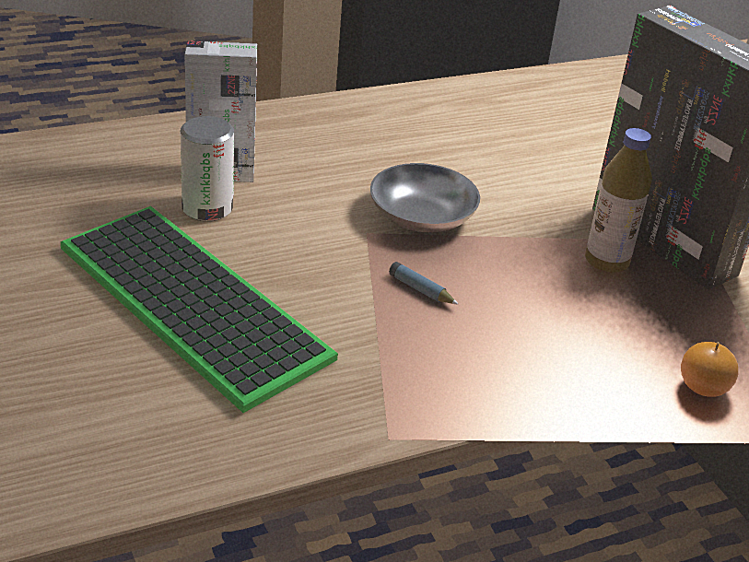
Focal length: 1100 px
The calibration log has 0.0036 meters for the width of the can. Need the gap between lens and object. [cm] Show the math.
0.0036 meters can't be right, so I'll go by the picture.
Real size ~ 6.5 cm
Opposite edges: (181, 169), (233, 169)
Apparent size = 233 - 181 = 52 px
Depth = focal length * real size / apparent size = 1100 * 6.5 / 52 = 137.5 cm
